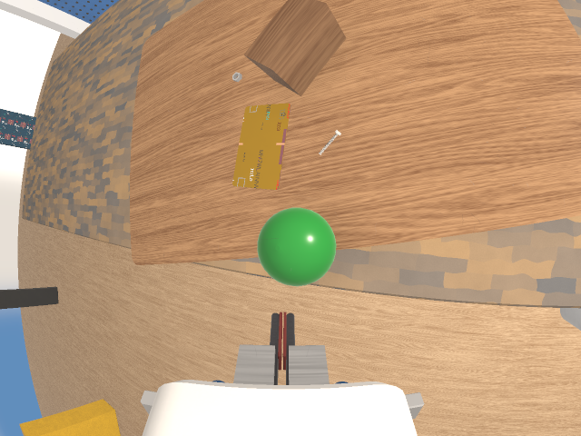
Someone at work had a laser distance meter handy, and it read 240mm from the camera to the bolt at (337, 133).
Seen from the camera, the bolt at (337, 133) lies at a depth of 240mm.
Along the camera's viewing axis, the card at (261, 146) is 277mm out.
